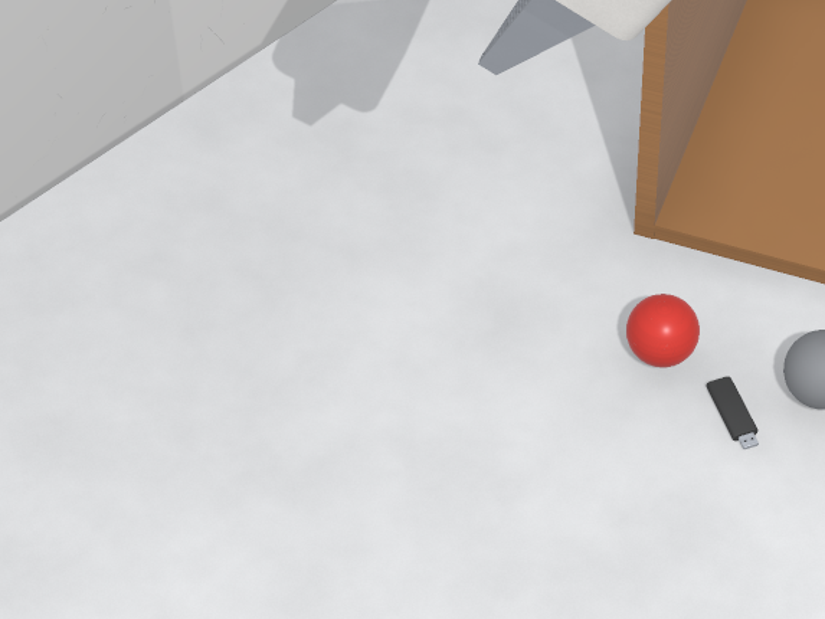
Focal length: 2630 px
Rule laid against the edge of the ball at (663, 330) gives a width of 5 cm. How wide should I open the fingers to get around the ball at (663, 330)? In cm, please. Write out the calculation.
True span ≈ 5.0 cm (from the question)
There's nothing to calculate: the width is 5.0 cm.
